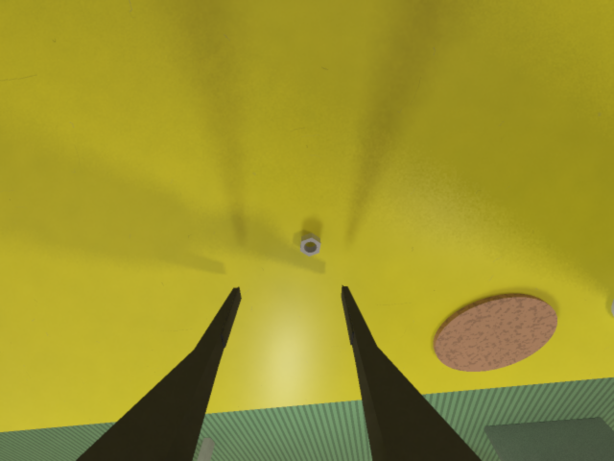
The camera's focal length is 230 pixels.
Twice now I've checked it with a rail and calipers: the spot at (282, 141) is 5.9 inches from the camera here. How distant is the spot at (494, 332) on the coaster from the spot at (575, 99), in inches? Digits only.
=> 8.2
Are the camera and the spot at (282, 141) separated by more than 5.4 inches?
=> Yes
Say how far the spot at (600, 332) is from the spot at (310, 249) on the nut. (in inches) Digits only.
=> 12.7
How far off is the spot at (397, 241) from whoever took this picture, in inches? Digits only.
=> 7.4
